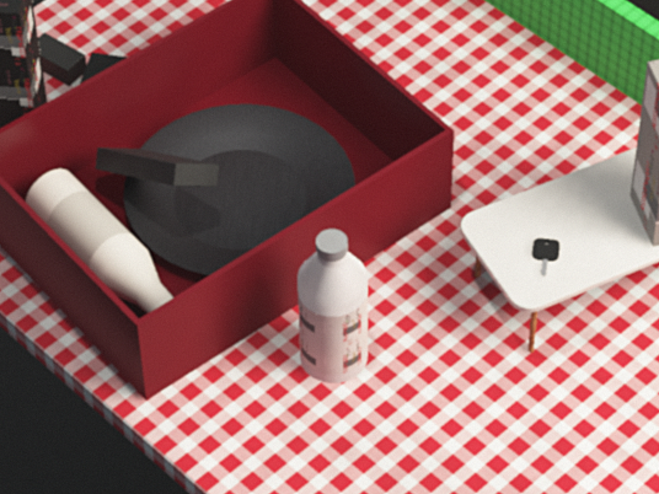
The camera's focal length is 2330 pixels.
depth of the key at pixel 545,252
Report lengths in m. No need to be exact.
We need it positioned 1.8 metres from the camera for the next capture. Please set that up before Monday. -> 2.3 metres
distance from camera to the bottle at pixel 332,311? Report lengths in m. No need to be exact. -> 2.2 metres
